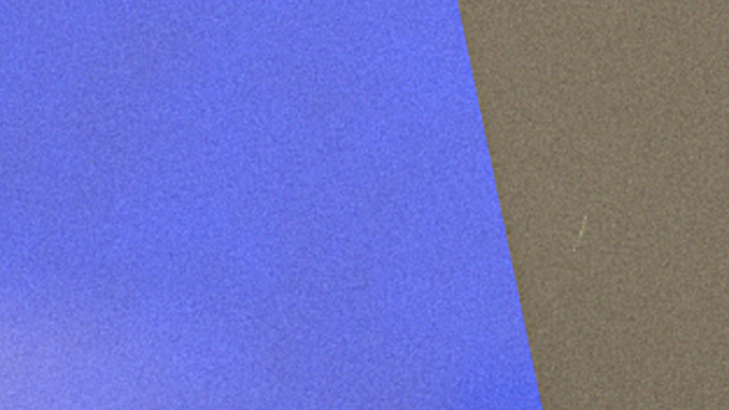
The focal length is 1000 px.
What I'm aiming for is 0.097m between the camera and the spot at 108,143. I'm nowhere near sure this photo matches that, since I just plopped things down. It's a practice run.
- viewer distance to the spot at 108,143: 0.347m
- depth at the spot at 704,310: 0.311m
